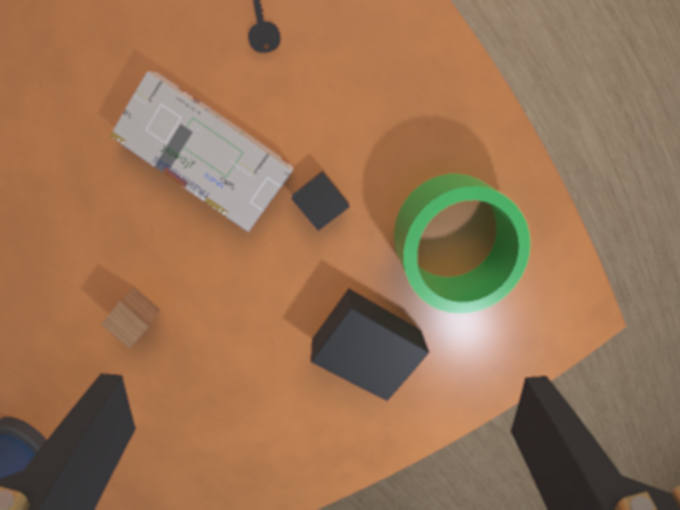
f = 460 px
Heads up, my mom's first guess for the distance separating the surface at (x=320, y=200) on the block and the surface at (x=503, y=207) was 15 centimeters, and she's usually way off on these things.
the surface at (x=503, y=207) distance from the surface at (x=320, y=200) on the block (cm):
13
